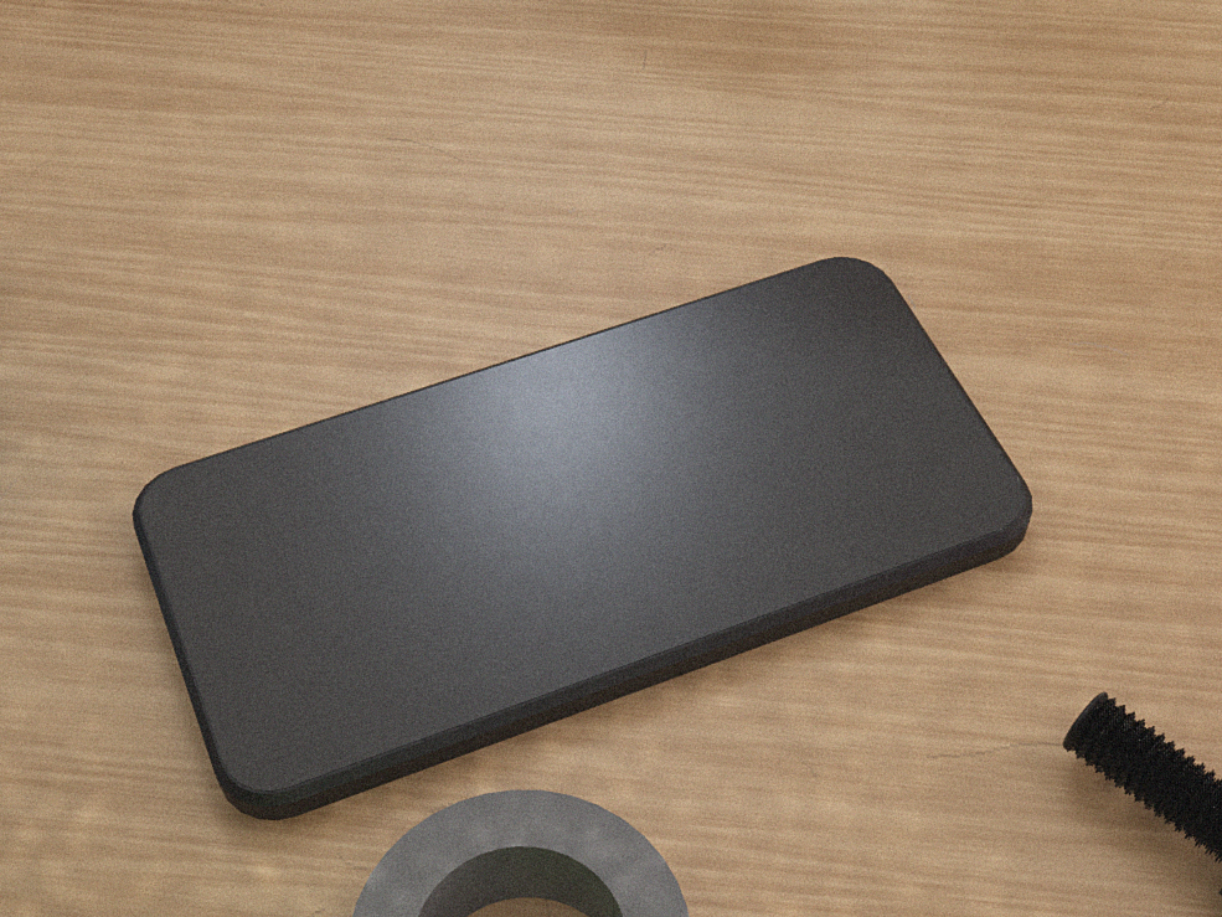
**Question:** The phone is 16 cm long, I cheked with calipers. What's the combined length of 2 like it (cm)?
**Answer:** 32 cm.

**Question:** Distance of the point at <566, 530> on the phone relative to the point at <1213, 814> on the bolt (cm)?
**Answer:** 13 cm.

